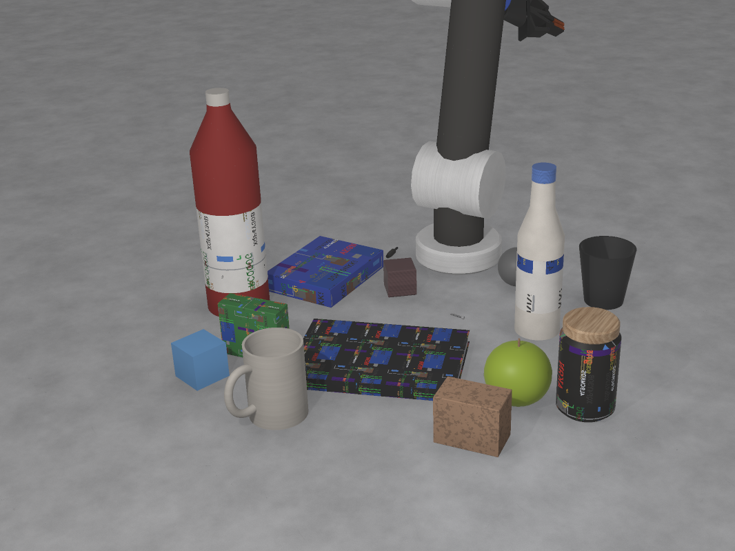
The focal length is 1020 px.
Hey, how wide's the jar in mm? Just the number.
68
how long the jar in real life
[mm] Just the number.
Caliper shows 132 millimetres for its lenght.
132
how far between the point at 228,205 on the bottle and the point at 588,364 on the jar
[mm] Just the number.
521
